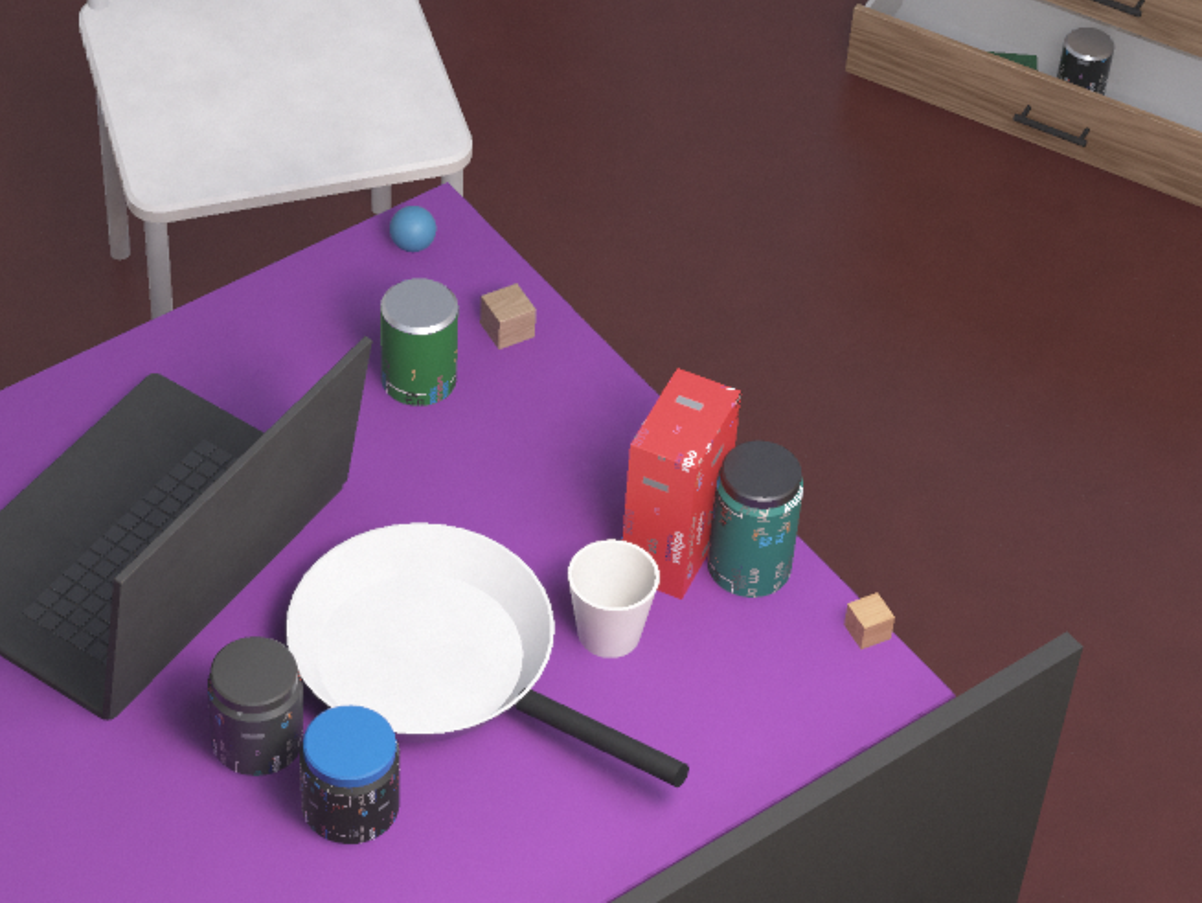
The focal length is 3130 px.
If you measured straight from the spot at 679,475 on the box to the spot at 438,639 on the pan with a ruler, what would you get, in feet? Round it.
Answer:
1 foot.
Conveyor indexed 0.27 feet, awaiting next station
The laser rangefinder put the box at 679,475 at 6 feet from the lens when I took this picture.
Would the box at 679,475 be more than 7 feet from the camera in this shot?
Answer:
Nope.
